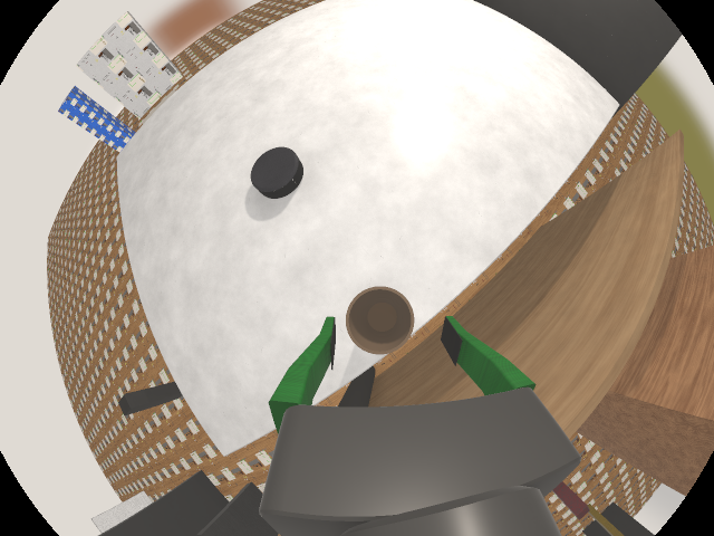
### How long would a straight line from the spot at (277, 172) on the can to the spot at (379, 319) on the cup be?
About 267 mm

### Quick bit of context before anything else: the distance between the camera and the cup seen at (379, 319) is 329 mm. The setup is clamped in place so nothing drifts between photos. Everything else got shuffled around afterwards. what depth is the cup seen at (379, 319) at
329 mm

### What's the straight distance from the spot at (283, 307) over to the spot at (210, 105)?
About 554 mm

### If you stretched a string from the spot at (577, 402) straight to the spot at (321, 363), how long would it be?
About 291 mm

